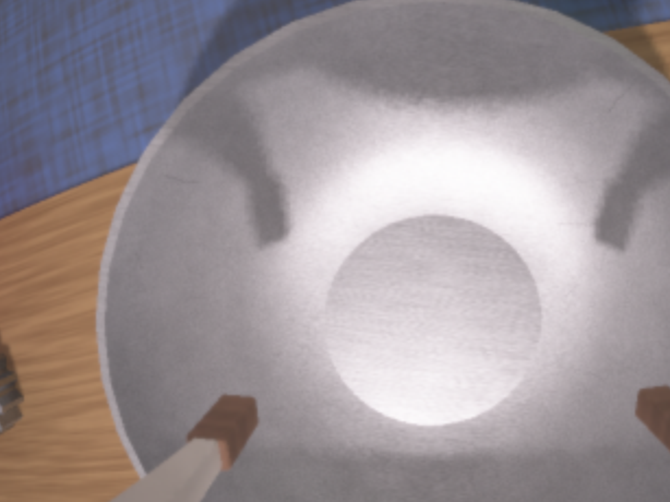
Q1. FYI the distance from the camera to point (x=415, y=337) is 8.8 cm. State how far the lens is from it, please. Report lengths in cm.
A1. 8.8 cm.

